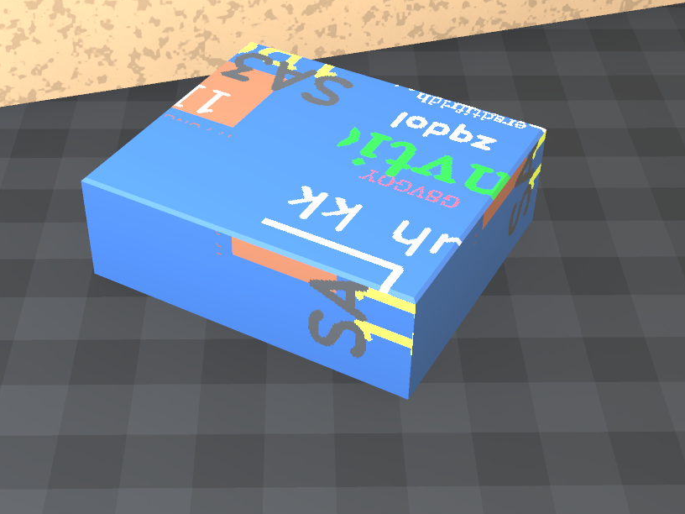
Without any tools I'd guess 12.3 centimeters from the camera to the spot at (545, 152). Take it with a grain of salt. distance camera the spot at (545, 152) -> 32.7 centimeters
